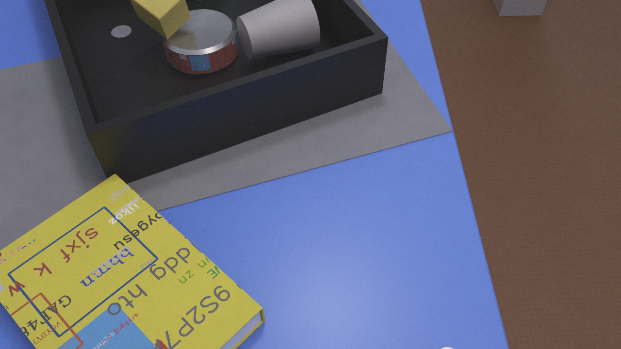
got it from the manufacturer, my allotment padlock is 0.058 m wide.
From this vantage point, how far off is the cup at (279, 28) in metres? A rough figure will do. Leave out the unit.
0.6
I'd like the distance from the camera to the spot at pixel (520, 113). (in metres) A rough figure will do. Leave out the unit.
1.6
